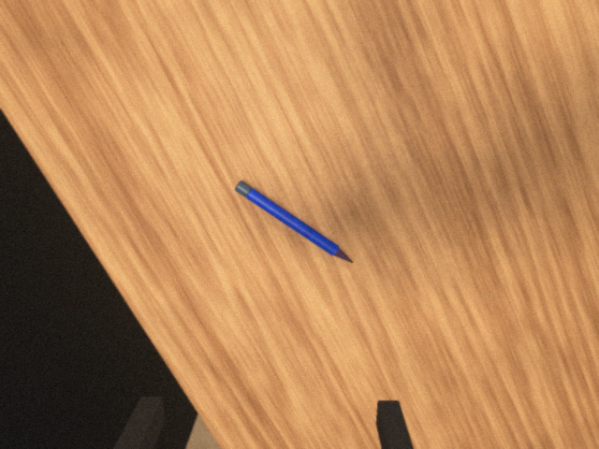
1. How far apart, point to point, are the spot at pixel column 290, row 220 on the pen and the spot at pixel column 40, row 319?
It comes to 61 cm.
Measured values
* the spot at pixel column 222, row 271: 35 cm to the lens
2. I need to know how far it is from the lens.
35 cm.
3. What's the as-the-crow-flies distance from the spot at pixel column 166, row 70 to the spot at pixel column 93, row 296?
Straight line: 70 cm.
